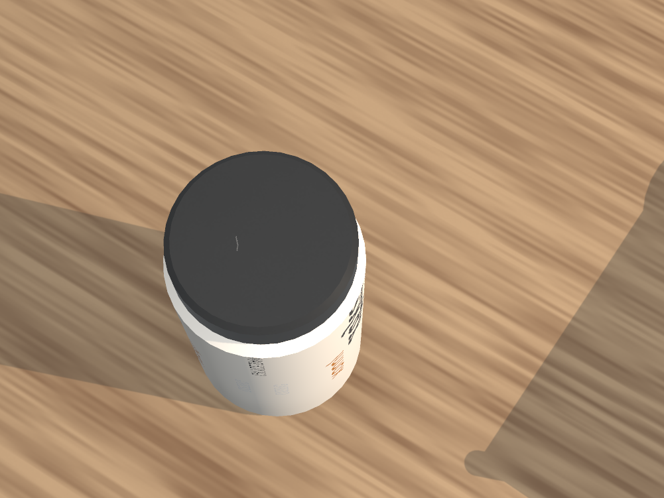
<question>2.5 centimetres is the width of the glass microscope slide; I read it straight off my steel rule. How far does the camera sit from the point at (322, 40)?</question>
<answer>52.1 centimetres</answer>
